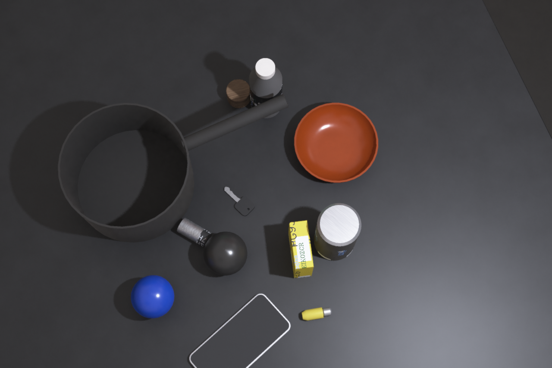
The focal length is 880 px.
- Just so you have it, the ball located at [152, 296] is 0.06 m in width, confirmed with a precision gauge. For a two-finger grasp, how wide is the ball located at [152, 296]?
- 0.06 m
